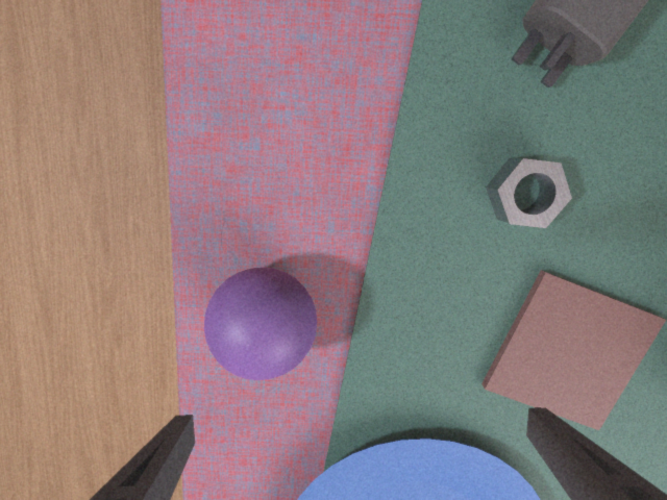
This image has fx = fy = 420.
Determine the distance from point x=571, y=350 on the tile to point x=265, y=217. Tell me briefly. About 8.8 inches.
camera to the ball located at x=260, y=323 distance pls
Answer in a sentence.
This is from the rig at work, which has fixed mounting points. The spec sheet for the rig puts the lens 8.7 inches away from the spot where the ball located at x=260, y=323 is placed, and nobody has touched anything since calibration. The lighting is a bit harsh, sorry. No need to estimate: it's 8.7 inches.
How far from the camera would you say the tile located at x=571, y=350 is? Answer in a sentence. The camera is 11.2 inches from the tile located at x=571, y=350.
